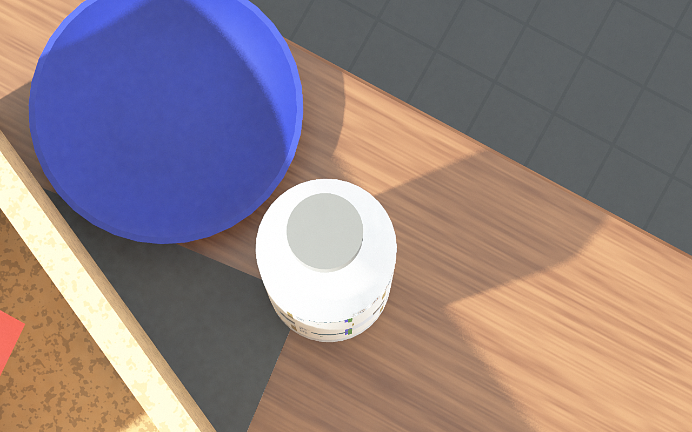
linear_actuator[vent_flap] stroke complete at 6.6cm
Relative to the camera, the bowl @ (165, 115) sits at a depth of 102.8cm.
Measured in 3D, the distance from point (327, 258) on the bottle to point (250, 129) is 20.3cm.
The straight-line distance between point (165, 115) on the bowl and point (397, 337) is 15.3cm.
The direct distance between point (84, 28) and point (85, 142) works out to 5.4cm.
